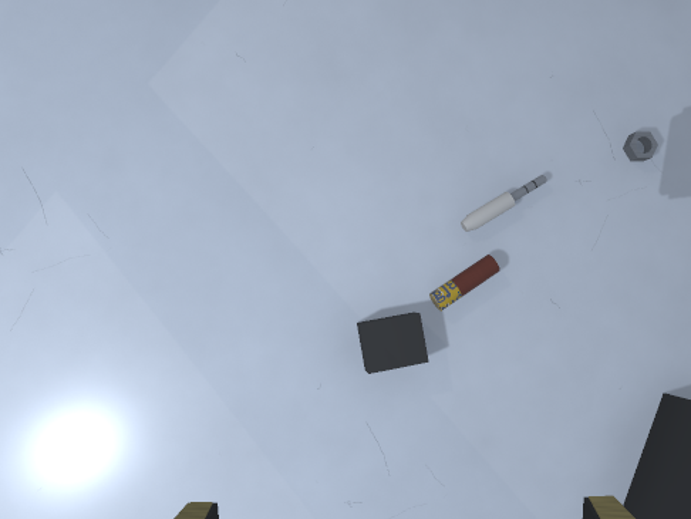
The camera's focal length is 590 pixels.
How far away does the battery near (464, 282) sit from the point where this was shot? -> It's 395 mm away.
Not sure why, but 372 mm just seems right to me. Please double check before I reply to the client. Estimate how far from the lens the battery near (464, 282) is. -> I'd say 395 mm.
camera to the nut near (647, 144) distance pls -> Looks like 420 mm.
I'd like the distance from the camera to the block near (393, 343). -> The camera is 380 mm from the block near (393, 343).
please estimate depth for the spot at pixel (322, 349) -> Approximately 400 mm.
